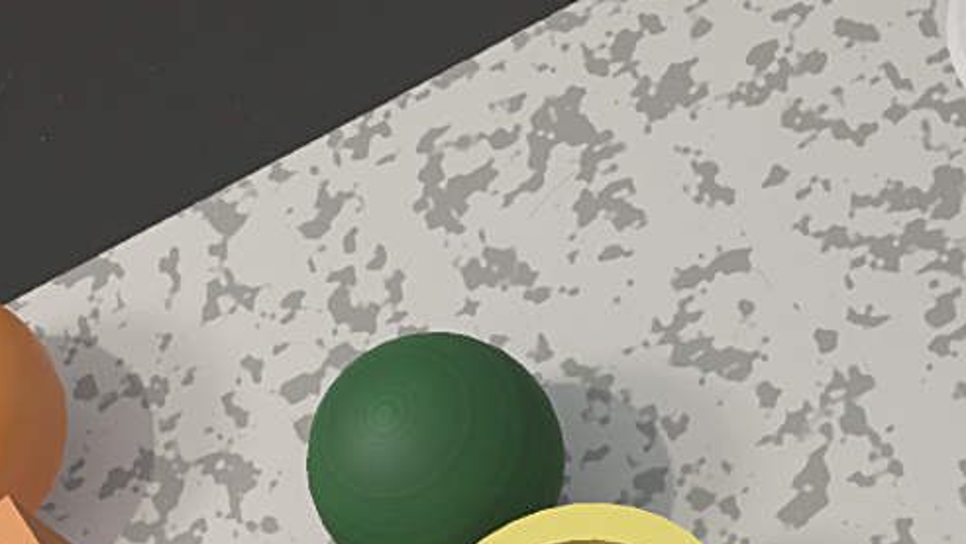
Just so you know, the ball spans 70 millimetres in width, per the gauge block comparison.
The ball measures 70 millimetres across.
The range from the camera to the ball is 1126 millimetres.
